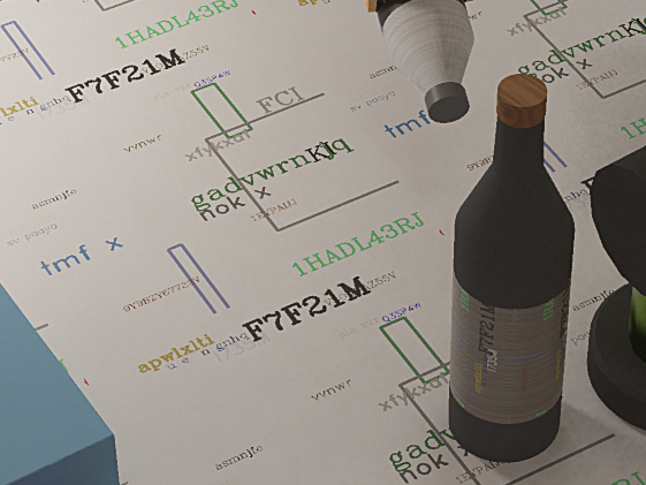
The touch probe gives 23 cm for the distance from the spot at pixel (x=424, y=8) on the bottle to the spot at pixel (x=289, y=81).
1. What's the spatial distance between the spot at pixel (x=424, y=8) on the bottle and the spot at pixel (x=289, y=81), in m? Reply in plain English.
A straight line from the spot at pixel (x=424, y=8) on the bottle to the spot at pixel (x=289, y=81) would be 0.23 m long.
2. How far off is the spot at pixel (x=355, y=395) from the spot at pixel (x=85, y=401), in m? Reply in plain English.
The vector from the spot at pixel (x=85, y=401) to the spot at pixel (x=355, y=395) has a length of 0.23 m.
